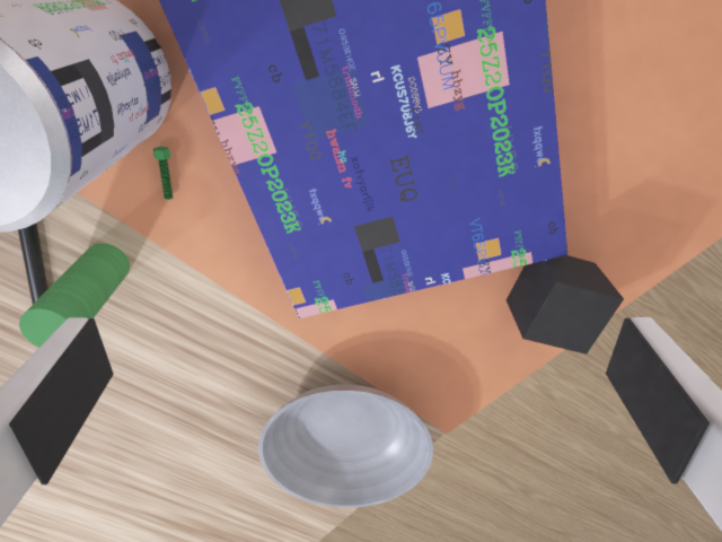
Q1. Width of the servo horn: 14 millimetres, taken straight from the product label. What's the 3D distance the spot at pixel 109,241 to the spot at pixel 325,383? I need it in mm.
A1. 171 millimetres

